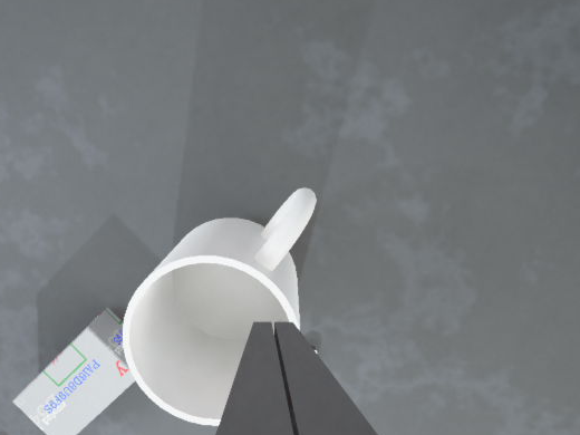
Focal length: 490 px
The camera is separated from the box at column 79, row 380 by 269 mm.
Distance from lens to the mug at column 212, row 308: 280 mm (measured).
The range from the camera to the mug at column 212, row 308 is 280 mm.
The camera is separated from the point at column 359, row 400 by 295 mm.
